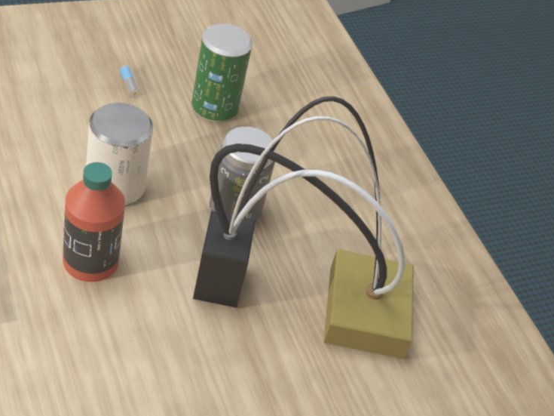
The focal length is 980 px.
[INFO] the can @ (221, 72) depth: 127.1 cm.
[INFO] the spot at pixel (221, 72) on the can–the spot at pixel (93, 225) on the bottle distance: 32.2 cm.
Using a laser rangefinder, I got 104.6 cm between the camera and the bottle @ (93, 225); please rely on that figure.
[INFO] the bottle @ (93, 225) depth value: 104.6 cm.
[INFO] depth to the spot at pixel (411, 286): 115 cm.
